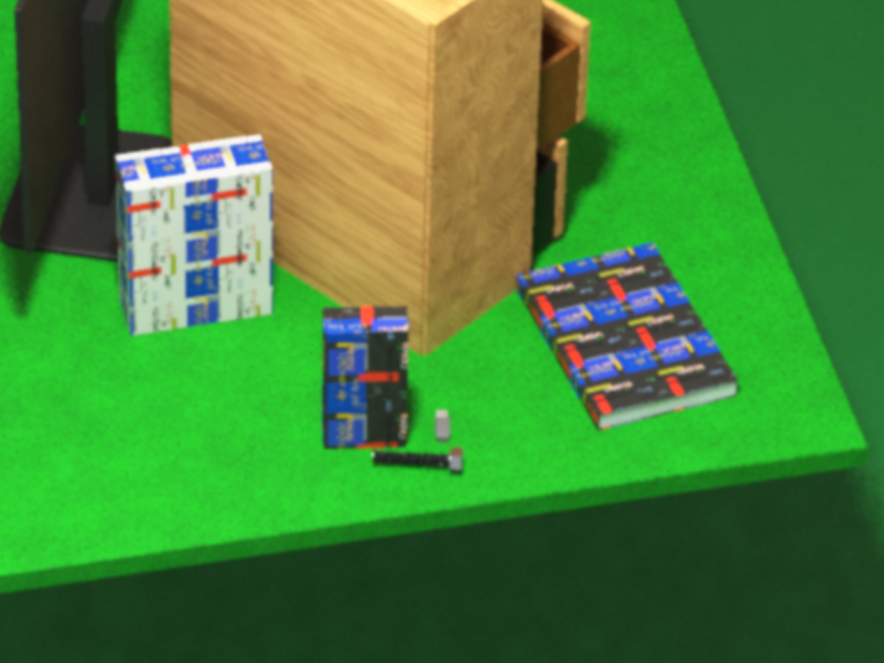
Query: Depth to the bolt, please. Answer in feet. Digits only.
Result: 17.4
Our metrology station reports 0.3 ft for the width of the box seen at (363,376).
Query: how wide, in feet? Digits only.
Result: 0.3
